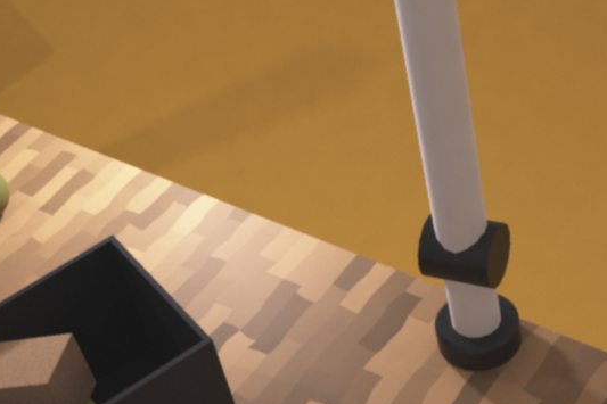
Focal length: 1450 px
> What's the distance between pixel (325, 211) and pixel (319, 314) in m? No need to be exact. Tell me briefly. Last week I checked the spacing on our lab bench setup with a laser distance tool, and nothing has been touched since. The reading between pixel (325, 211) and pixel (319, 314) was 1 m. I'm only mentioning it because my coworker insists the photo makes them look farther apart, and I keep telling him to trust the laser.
1 m, as you mentioned.
